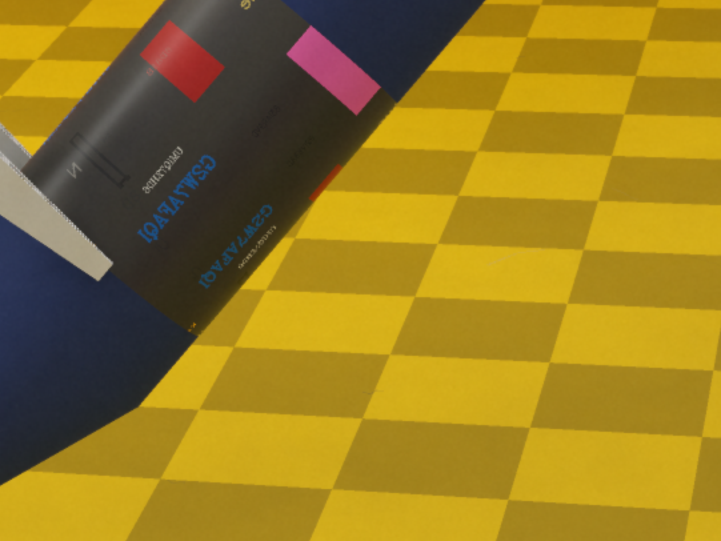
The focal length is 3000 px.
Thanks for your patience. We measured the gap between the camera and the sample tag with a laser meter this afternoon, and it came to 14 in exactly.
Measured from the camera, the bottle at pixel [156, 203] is 28 in away.
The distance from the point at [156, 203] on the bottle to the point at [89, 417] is 2 in.
